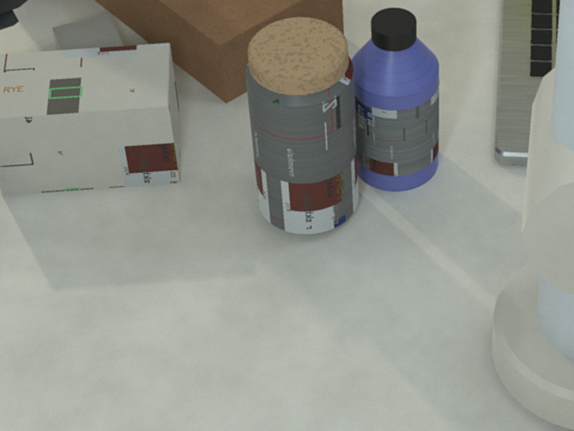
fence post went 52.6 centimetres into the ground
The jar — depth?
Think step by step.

Physical size: about 14.8 cm
Edges: (297, 17), (306, 234)
Size in pixels = sqrt((306 - 297)^2 + (234 - 17)^2) = 217 px
Focal length: about 1600 px
Depth = focal length * physical size / size in pixels = 1600 * 14.8 / 217 = 109.1 cm
